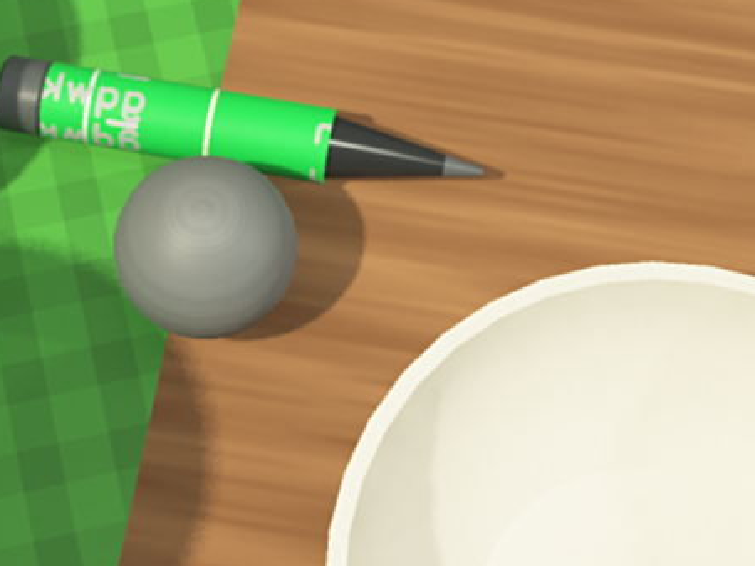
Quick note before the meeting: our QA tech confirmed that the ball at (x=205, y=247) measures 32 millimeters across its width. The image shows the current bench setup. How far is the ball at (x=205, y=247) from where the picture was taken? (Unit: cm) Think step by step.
Actual size = 3.2 cm (as stated)
Edge pixels: (114, 246), (296, 246)
Size in the image = 296 - 114 = 182 px
Focal length ≈ 1950 px
Depth = focal length * actual size / size in the image = 1950 * 3.2 / 182 = 34.3 cm
